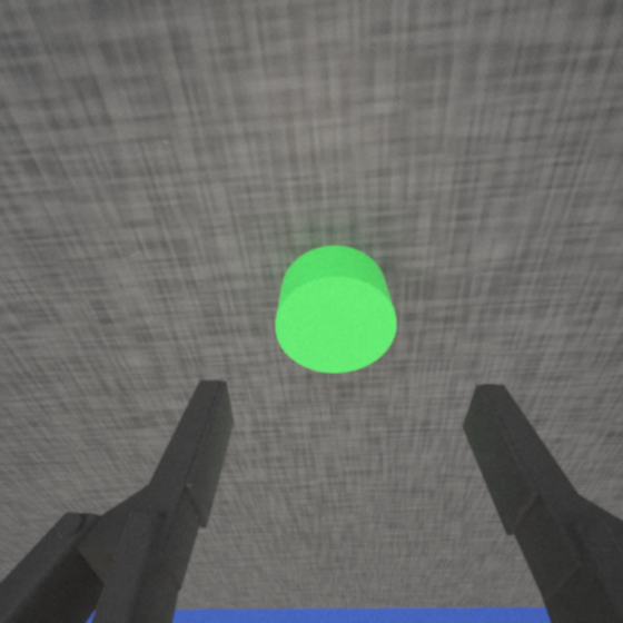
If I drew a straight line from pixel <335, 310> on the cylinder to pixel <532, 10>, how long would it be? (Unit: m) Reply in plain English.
Roughly 0.118 m.
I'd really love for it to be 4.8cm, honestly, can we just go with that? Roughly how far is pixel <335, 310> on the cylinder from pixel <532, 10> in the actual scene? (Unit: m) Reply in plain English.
That's roughly 0.118 m.
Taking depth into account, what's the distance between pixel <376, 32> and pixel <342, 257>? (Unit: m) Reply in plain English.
approx 0.077 m
